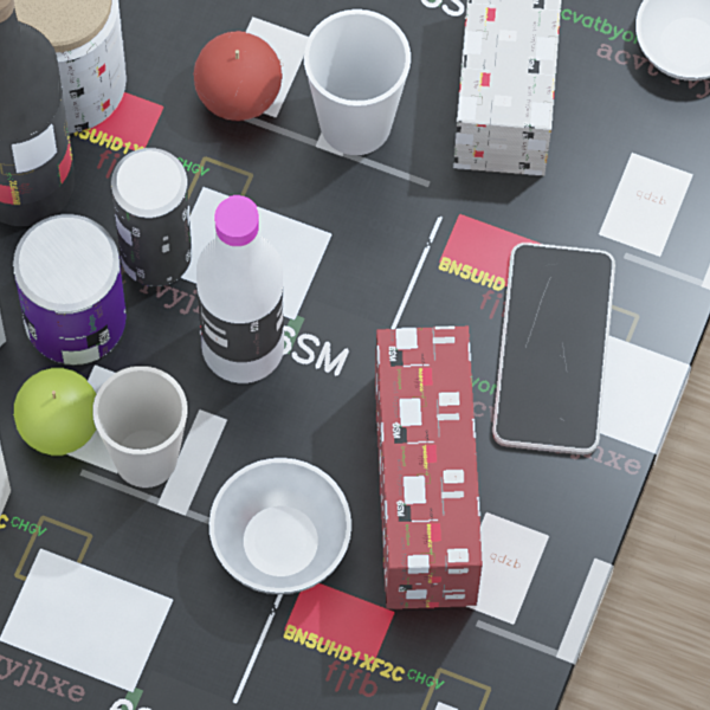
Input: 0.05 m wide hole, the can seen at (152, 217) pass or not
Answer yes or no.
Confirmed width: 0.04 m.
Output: yes
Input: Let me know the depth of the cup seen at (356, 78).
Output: 2.09 m
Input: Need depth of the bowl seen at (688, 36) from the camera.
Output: 2.11 m
